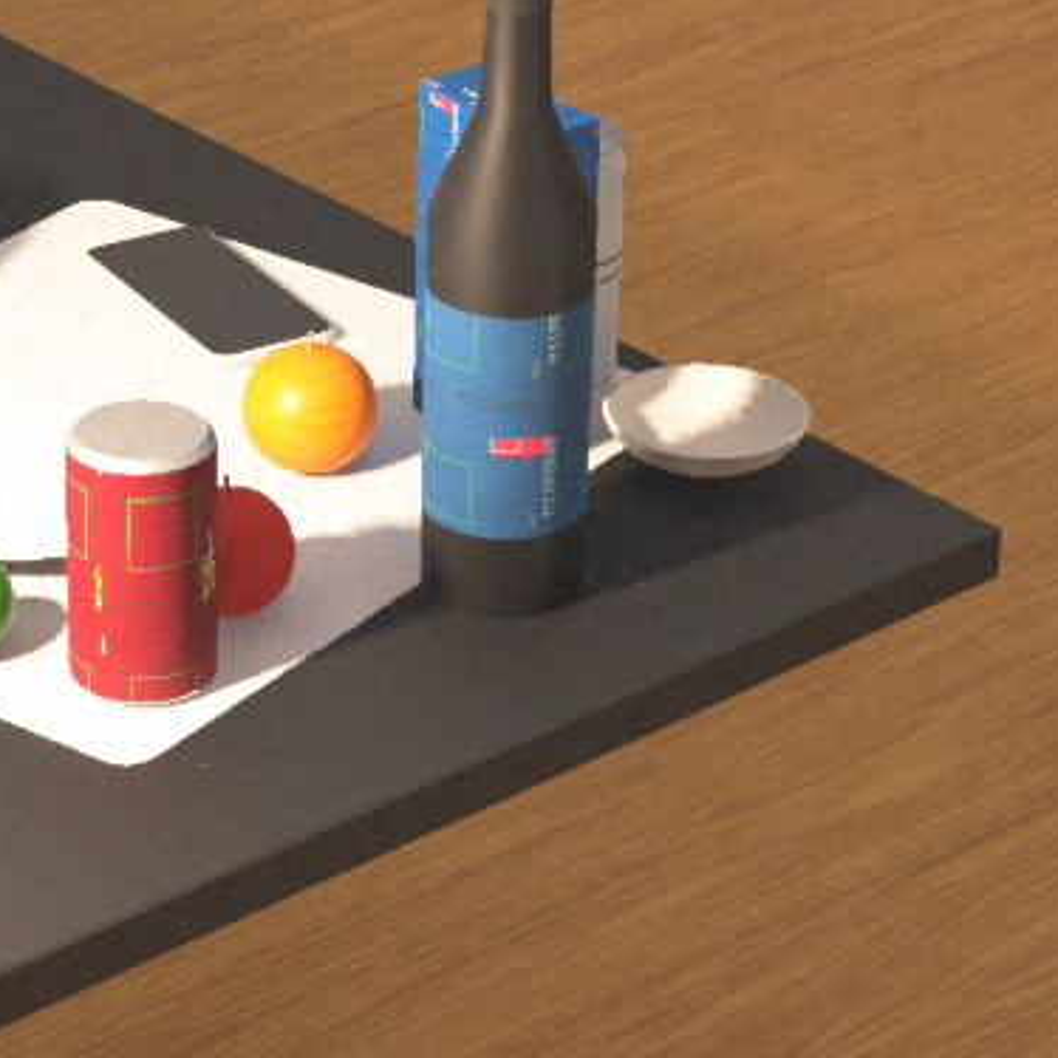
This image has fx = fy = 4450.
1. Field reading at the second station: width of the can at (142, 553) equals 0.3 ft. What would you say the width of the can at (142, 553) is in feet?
0.3
